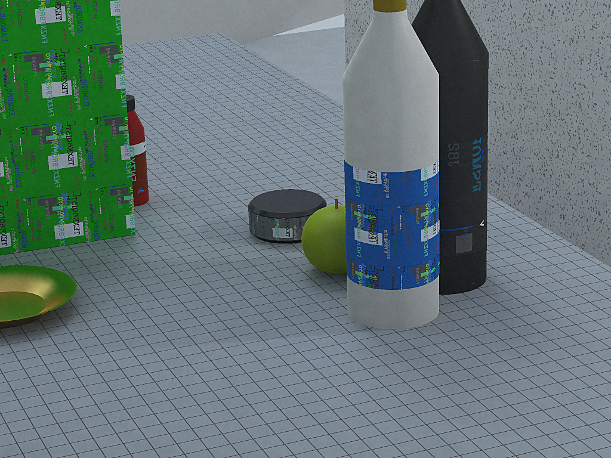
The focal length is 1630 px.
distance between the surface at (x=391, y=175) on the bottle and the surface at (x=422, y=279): 0.11 metres
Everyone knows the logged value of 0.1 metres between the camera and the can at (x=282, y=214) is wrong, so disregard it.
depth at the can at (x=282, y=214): 1.73 metres
